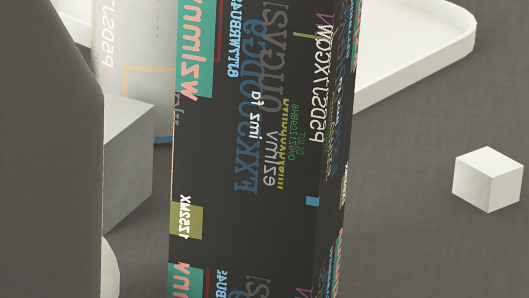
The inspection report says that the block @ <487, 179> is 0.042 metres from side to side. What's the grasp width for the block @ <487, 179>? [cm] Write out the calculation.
True size = 4.2 cm (given)
So the width is 4.2 cm.
